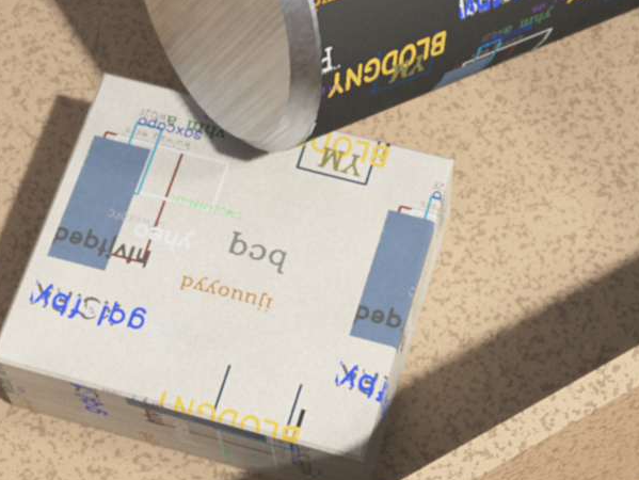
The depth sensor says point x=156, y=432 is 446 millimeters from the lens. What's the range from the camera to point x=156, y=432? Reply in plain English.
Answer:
Depth: 446 millimeters.
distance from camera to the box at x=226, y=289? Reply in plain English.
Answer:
That's 438 millimeters.
